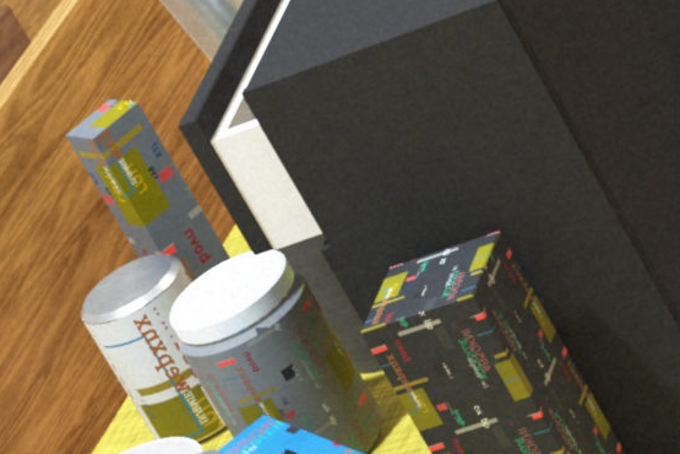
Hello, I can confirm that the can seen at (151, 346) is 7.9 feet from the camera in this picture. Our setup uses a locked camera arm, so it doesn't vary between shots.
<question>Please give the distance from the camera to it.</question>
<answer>7.9 feet</answer>
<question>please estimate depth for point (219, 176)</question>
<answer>roughly 7 feet</answer>
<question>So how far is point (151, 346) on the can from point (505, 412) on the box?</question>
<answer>roughly 1.2 feet</answer>
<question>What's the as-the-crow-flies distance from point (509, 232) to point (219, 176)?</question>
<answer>roughly 0.4 feet</answer>
